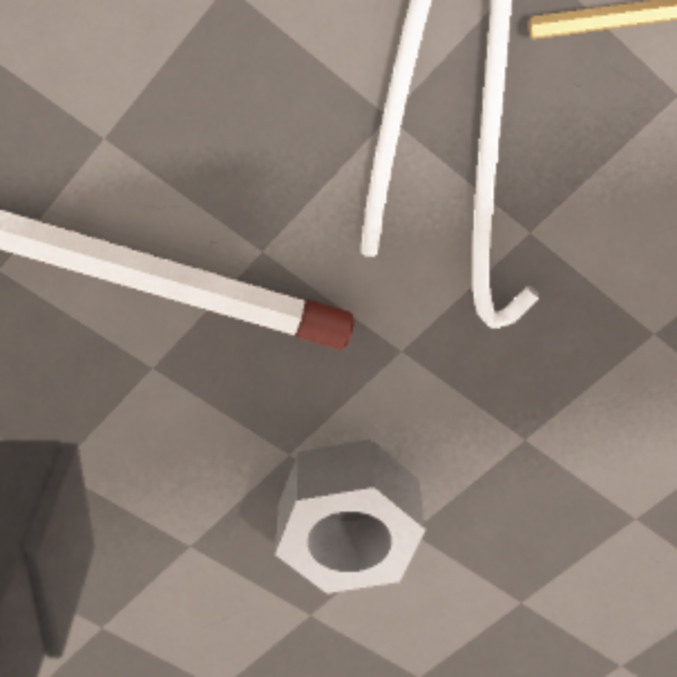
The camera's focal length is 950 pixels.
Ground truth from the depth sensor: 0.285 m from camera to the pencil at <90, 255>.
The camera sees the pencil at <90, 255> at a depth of 0.285 m.
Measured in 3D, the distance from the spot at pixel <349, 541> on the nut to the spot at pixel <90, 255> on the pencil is 0.145 m.
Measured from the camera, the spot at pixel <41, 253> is 0.284 m away.
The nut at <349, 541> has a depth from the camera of 0.357 m.
